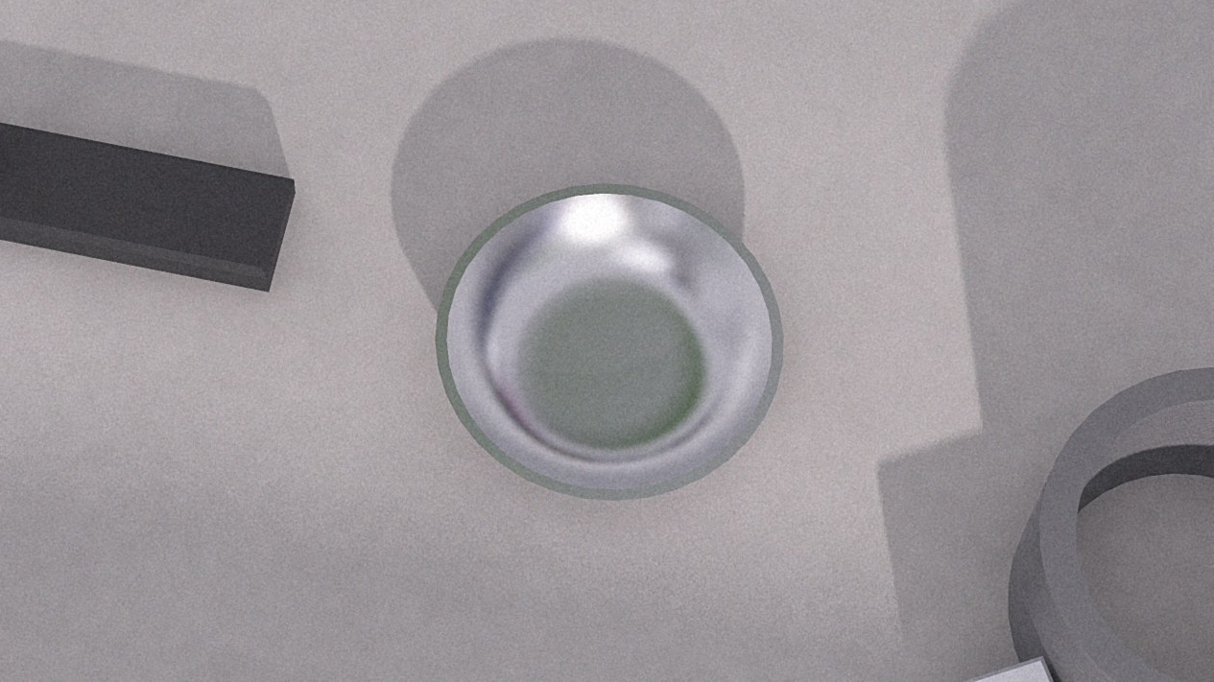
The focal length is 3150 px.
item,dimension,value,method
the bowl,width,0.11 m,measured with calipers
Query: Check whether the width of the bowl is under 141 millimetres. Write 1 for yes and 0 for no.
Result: 1
